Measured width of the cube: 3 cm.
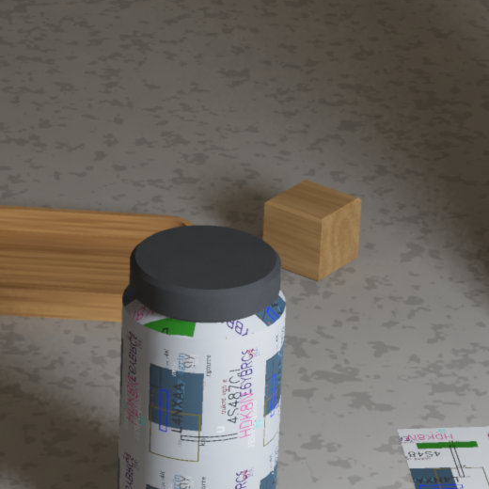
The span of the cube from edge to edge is 3 cm.
